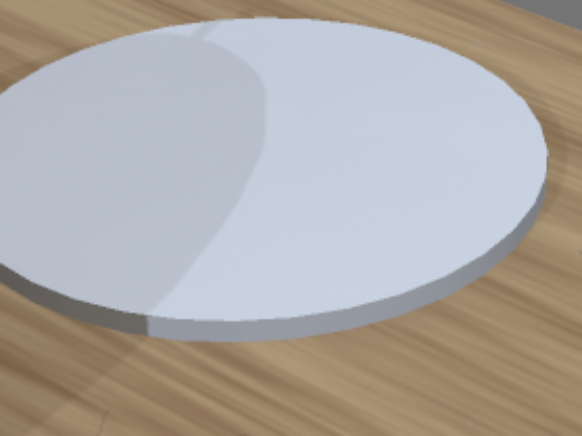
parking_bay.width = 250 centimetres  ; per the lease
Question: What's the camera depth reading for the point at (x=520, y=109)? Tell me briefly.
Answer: The z-distance from the camera to the point at (x=520, y=109) is 45.1 centimetres.

